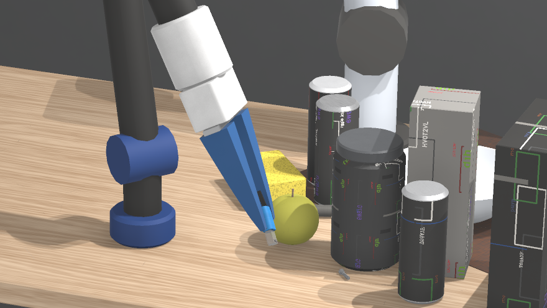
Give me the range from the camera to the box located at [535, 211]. 2.68m
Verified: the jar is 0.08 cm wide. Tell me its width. It looks closer to 0.08m, so I'd double-check that 0.08 cm.
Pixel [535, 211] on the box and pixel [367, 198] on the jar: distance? 0.23m
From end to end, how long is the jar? 0.17m
